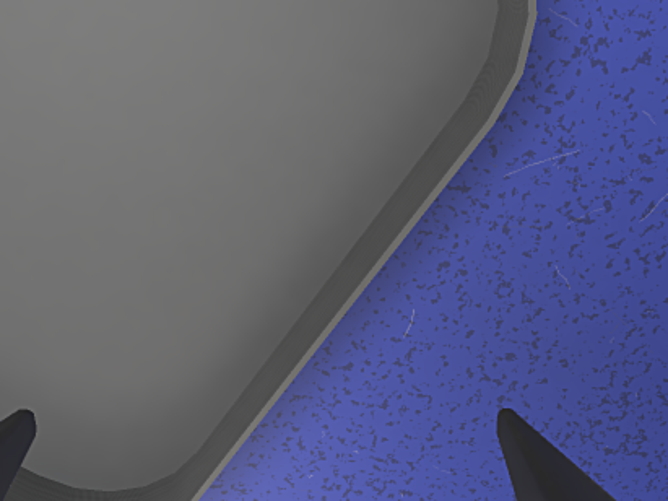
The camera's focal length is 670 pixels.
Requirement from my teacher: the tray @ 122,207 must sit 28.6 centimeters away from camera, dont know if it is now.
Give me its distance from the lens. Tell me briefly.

The tray @ 122,207 sits 27.3 centimeters from the camera.

